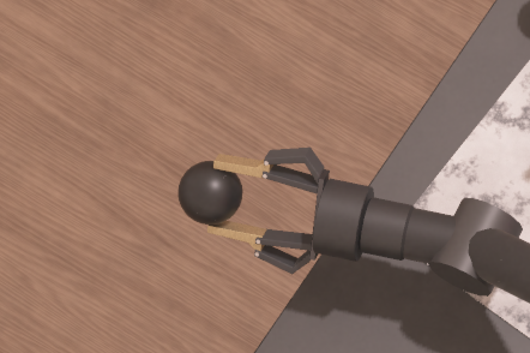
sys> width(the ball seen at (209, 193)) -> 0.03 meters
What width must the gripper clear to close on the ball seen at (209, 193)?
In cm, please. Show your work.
Physical size ≈ 3.0 cm, as given
There's nothing to calculate: the width is 3.0 cm.
